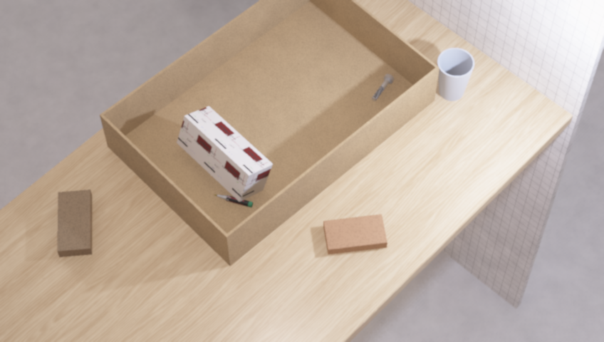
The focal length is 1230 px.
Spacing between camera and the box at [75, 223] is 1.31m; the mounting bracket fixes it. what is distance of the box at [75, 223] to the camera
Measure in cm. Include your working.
Distance from the camera = 131.0 cm (from the question)
There's nothing to calculate: the depth is 131.0 cm.
